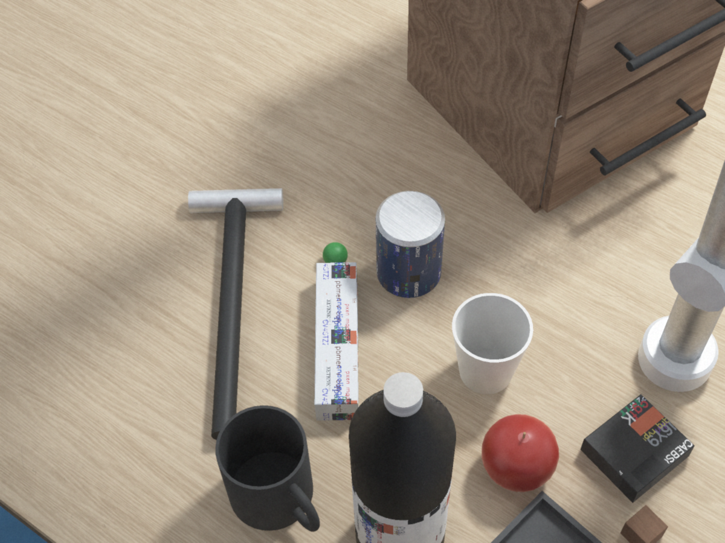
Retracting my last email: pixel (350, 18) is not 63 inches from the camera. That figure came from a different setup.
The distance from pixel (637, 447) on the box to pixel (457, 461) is 7 inches.
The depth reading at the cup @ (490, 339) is 47 inches.
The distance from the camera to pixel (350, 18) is 59 inches.
